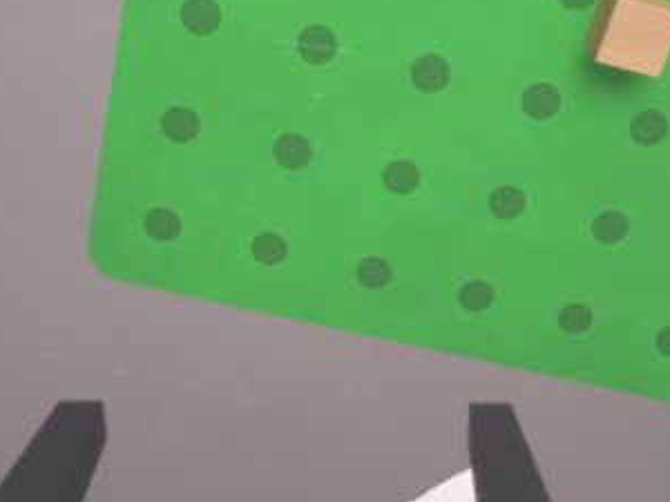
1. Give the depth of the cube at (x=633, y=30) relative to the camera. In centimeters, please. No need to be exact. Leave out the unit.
35
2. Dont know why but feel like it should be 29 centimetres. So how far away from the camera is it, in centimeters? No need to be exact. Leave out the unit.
35
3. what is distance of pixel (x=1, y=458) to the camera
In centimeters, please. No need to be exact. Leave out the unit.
47
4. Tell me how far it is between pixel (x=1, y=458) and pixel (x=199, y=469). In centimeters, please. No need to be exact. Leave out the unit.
9
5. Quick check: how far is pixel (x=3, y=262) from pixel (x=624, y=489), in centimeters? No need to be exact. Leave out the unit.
29
